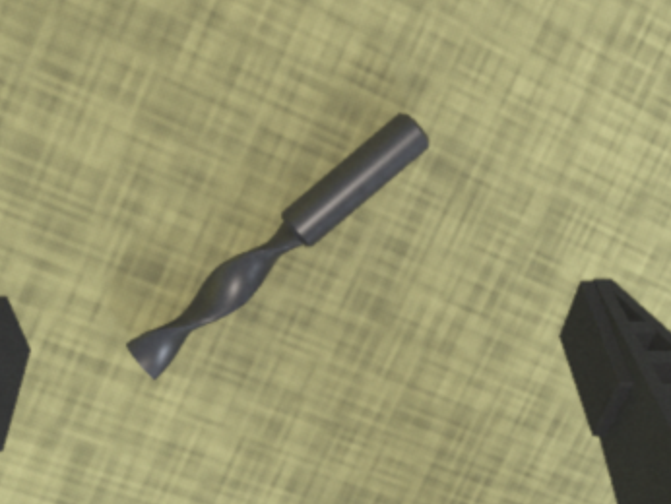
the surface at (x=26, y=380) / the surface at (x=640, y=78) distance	0.19 meters
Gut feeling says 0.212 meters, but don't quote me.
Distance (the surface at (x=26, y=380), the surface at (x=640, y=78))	0.19 meters
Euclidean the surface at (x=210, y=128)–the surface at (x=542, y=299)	0.109 meters
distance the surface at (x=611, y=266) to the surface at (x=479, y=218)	0.045 meters
